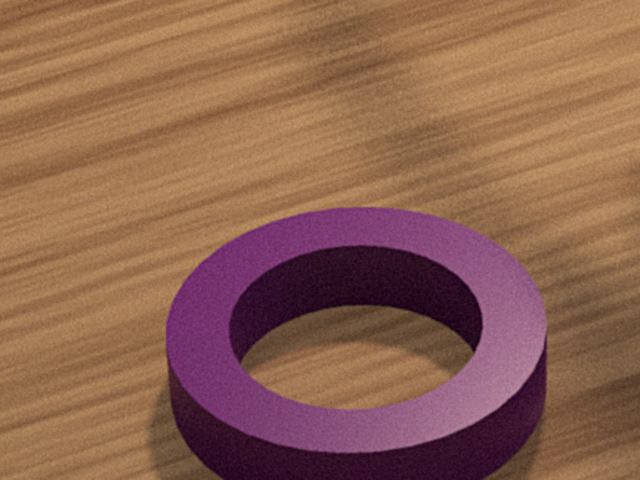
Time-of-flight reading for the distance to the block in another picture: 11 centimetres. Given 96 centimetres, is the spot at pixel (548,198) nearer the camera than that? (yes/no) no
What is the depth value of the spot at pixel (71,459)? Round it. It's roughly 119 centimetres from the lens.
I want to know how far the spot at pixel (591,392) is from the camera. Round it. Close to 120 centimetres.
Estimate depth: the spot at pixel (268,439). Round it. It's about 116 centimetres away.
